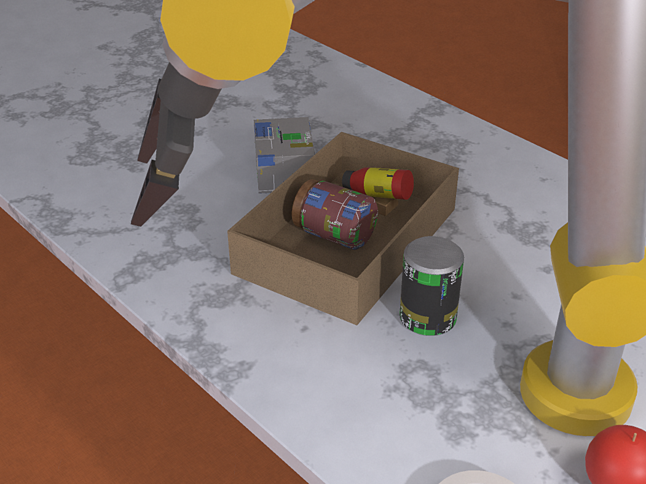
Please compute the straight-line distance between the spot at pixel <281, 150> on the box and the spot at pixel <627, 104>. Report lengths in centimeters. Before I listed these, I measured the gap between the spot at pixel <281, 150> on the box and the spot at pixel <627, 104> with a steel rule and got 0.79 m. 79
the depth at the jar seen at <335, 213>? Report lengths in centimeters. 145
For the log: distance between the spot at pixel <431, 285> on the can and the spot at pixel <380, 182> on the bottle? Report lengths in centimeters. 30.9
